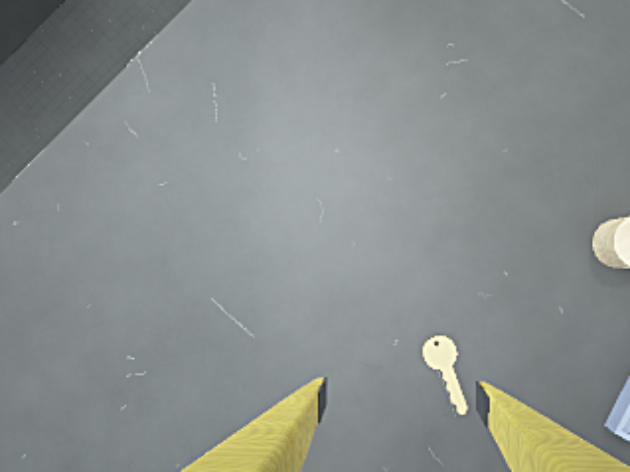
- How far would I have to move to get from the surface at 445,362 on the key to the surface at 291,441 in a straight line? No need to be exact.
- It's about 0.17 meters.
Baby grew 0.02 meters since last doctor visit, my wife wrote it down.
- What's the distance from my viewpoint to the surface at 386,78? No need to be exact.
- It's about 0.27 meters away.
